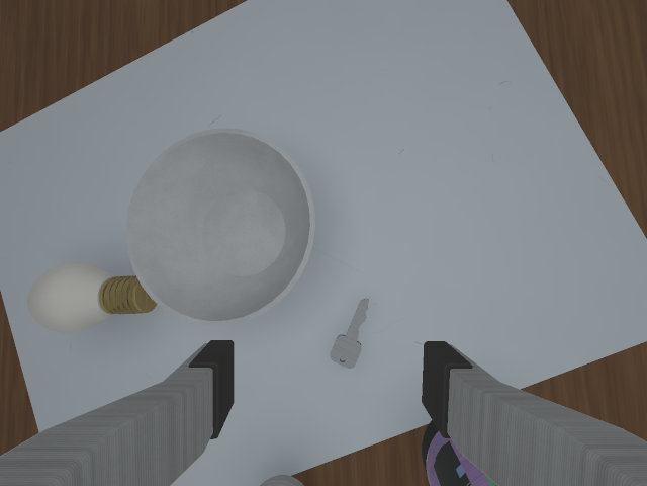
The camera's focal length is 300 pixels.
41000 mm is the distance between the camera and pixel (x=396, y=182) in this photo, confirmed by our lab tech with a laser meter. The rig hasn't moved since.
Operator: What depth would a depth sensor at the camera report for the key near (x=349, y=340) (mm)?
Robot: approx. 204 mm
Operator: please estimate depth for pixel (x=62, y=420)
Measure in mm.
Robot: approx. 230 mm
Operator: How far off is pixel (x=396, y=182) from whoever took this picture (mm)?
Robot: I think there's been a mix-up: it looks like 213 mm, not 41000 mm.
